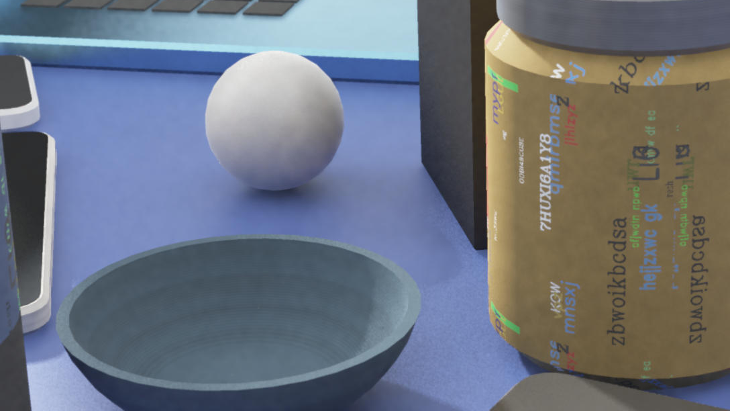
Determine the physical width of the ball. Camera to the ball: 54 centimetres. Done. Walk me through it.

Depth = 54.0 cm (given)
Opposite edges: (205, 120), (343, 120)
Size in pixels = 343 - 205 = 138 px
Focal length ≈ 1790 px
Actual size = depth · size in pixels / focal length = 54.0 · 138 / 1790 = 4.2 cm
